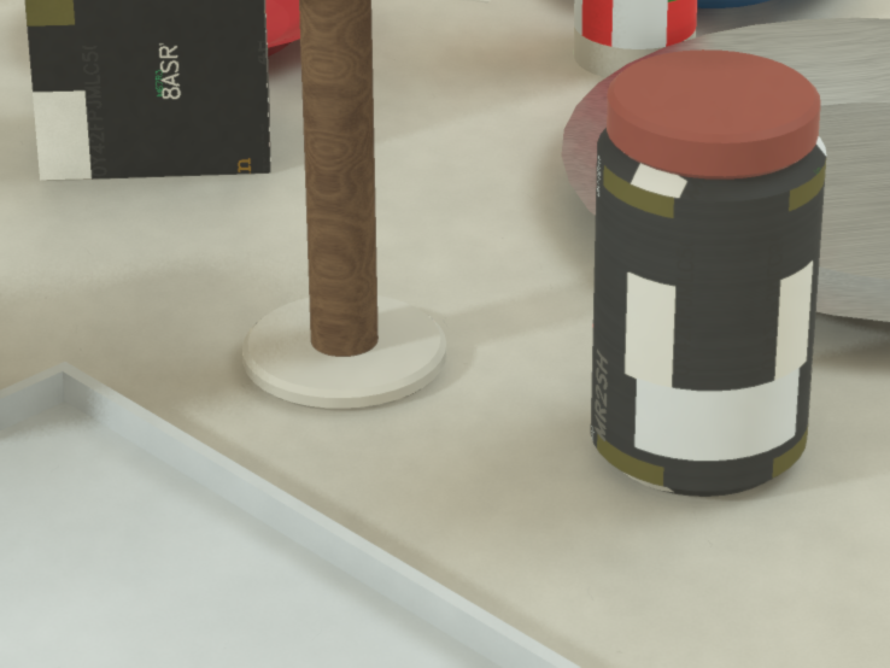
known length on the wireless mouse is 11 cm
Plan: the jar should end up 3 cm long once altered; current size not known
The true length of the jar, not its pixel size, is 14 cm.
